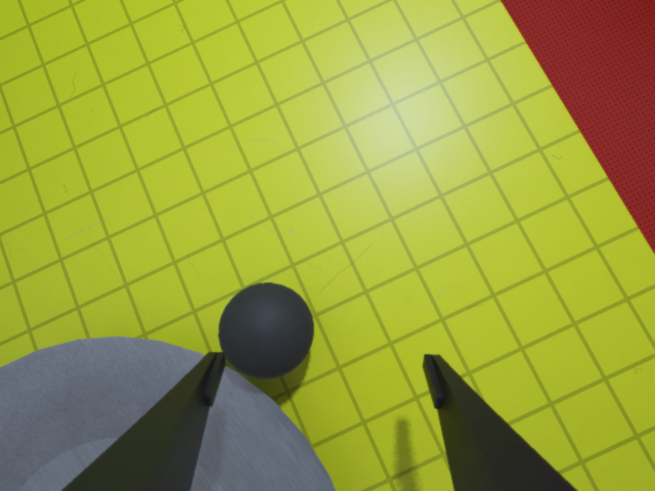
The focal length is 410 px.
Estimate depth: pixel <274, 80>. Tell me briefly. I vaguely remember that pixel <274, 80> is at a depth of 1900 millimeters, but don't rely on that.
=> Approximately 212 millimeters.
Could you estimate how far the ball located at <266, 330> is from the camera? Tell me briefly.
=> Close to 155 millimeters.
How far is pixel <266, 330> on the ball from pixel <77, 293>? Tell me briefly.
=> About 111 millimeters.
